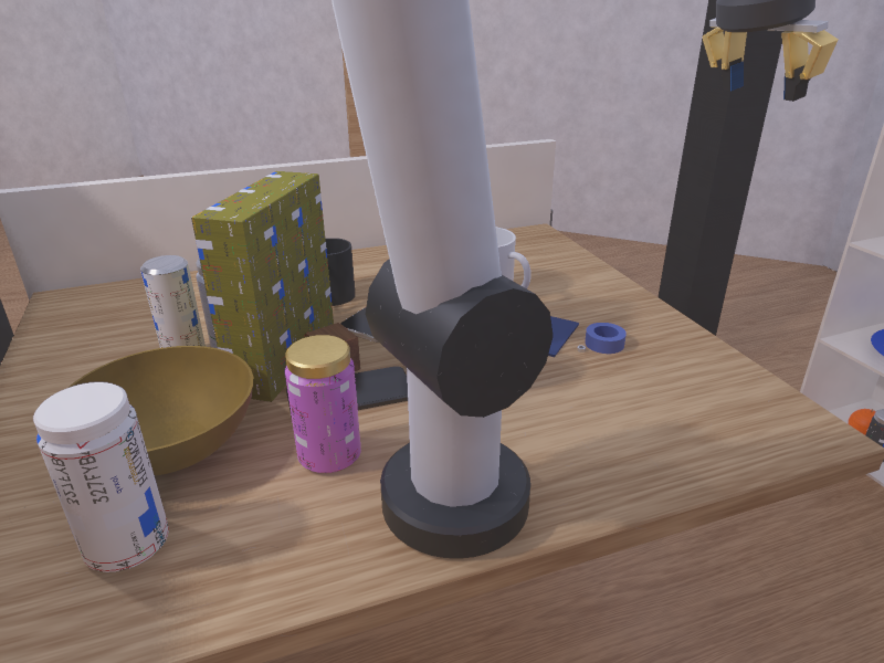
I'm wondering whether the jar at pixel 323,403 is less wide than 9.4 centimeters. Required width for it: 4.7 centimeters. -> yes
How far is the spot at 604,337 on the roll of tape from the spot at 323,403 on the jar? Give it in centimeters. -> The vector from the spot at 604,337 on the roll of tape to the spot at 323,403 on the jar has a length of 40.6 centimeters.
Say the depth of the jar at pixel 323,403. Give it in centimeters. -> Along the camera's viewing axis, the jar at pixel 323,403 is 59.4 centimeters out.
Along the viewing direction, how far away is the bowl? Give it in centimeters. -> The distance between the lens and the bowl is 72.8 centimeters.
